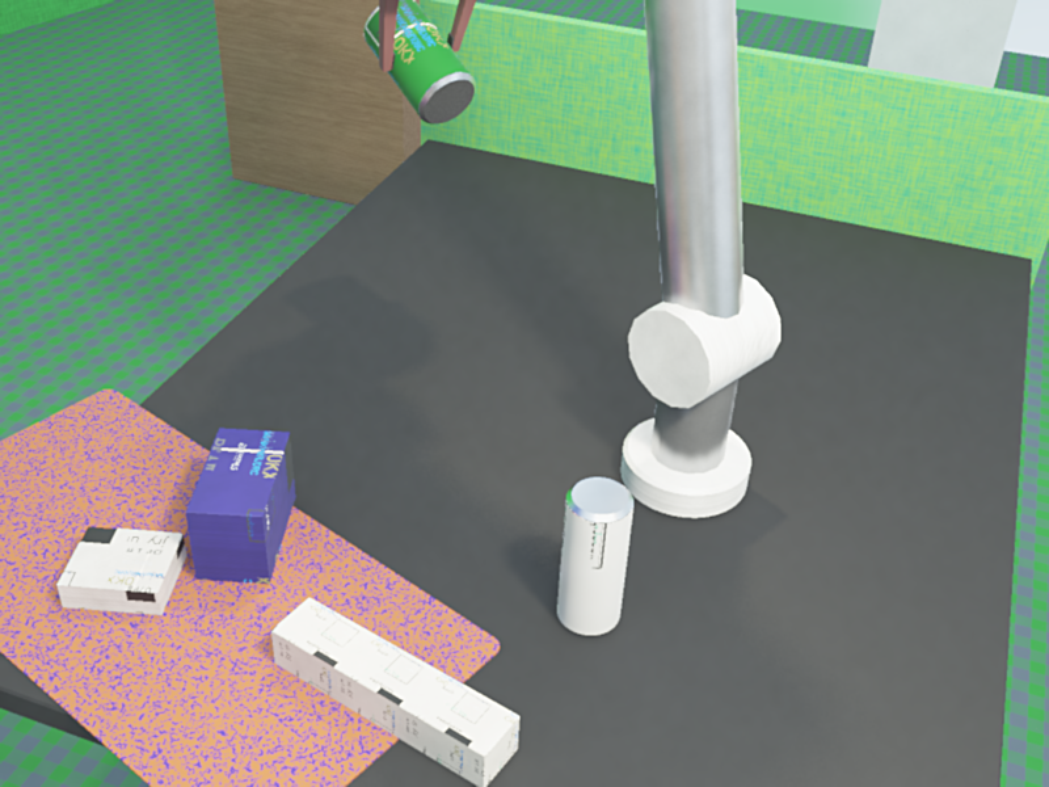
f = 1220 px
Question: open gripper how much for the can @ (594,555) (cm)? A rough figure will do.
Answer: 5

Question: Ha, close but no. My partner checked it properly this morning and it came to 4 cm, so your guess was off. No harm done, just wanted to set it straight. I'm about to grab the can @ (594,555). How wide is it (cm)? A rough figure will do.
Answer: 4

